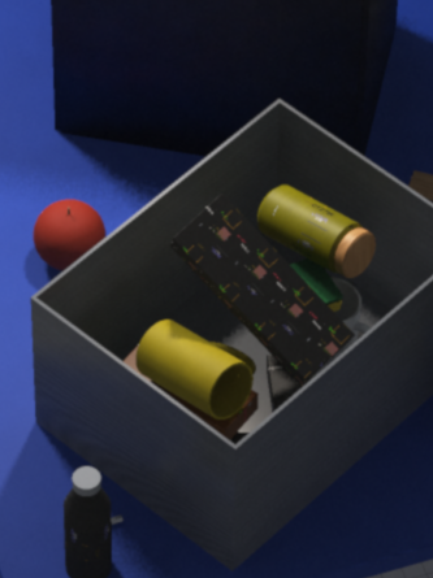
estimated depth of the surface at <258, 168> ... 434 cm.
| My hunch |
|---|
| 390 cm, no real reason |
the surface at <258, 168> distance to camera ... 434 cm.
